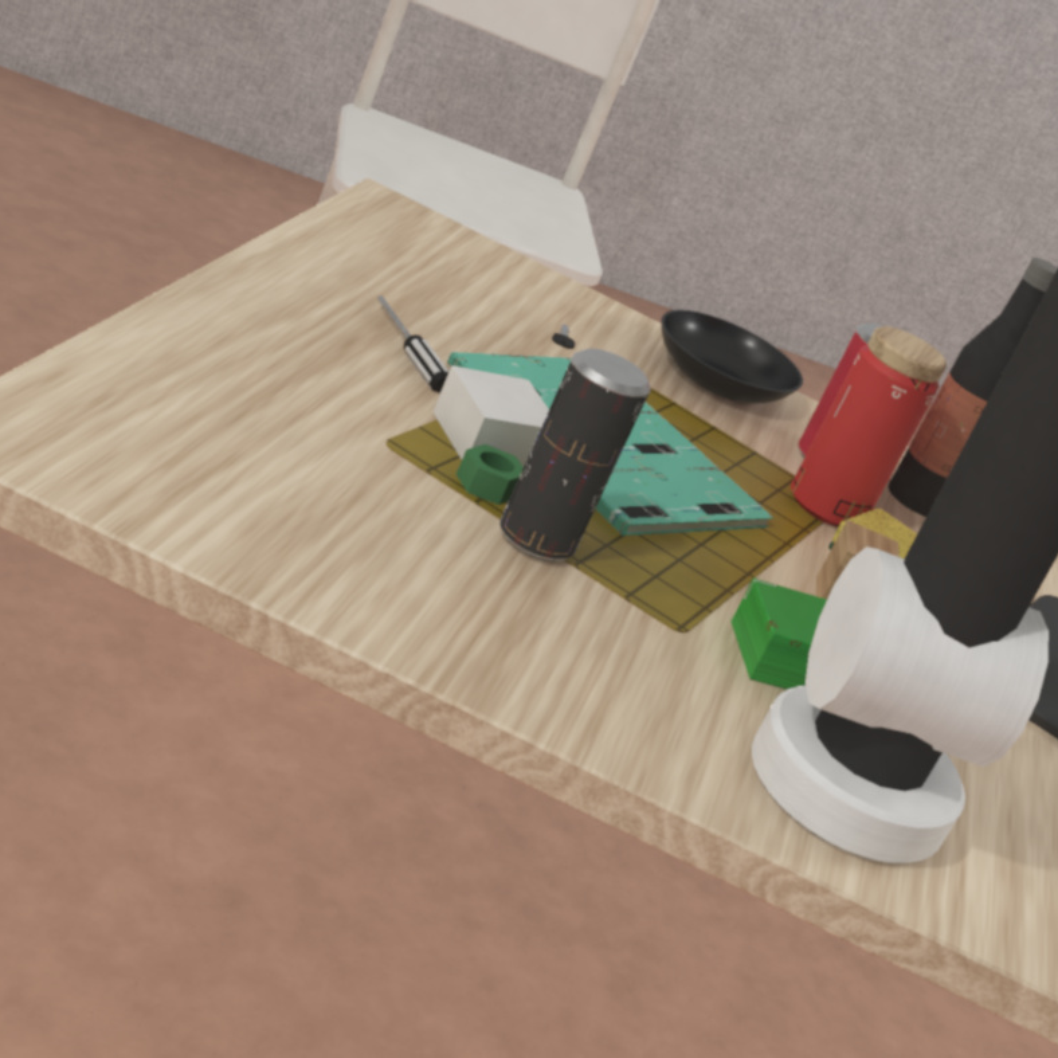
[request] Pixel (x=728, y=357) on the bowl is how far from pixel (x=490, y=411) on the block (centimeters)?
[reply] Roughly 42.7 centimetres in a straight line.
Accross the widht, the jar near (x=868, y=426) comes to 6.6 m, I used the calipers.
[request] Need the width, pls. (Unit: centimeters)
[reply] I think there's been a mix-up: it looks like 6.6 centimetres, not 6.6 m.
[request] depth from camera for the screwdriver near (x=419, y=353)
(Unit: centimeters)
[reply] 129.4 centimetres from the camera.
